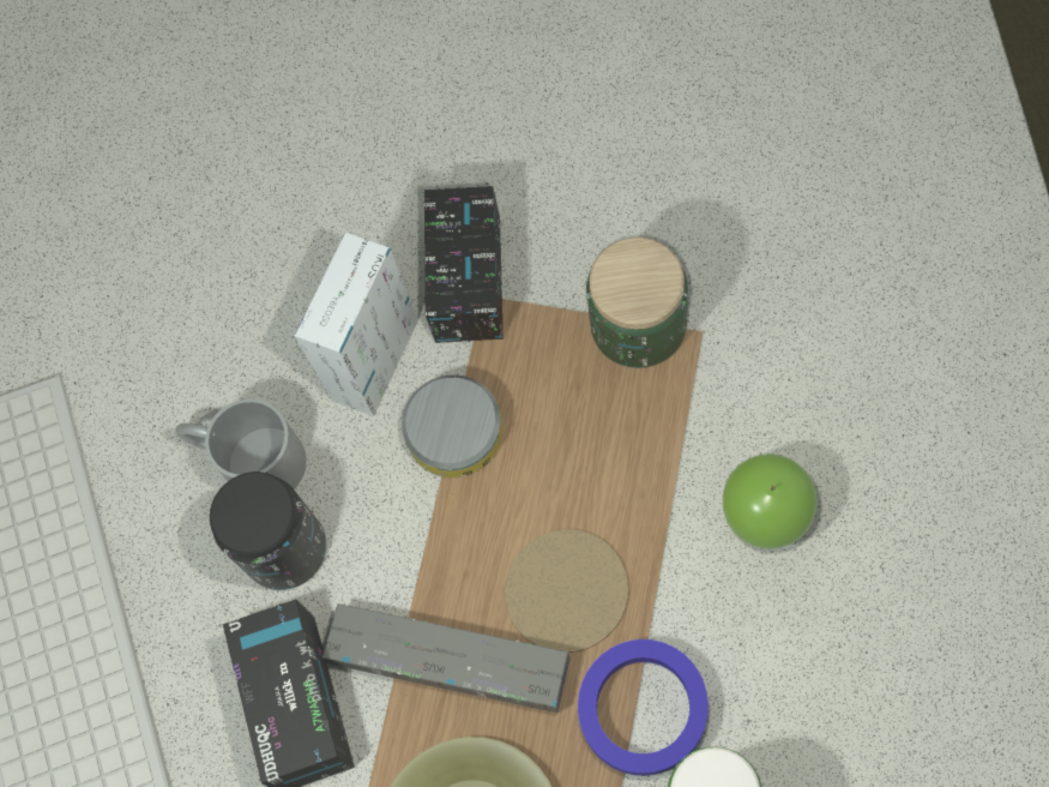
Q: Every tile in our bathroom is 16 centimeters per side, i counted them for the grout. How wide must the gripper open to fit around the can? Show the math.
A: Depth ≈ 142.1 cm
Opposite edges: (405, 442), (499, 410)
Apparent size = √((499 - 405)² + (442 - 410)²) = 99 px
Focal length ≈ 1660 px
Real size = depth · apparent size / focal length = 142.1 · 99 / 1660 = 8.5 cm
